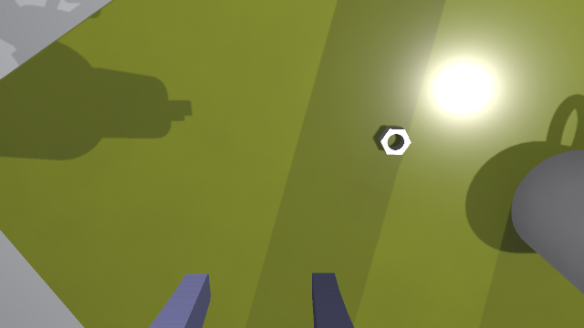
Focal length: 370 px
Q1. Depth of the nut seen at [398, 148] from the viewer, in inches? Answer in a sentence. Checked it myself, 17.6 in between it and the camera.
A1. The camera is 17.6 in from the nut seen at [398, 148].

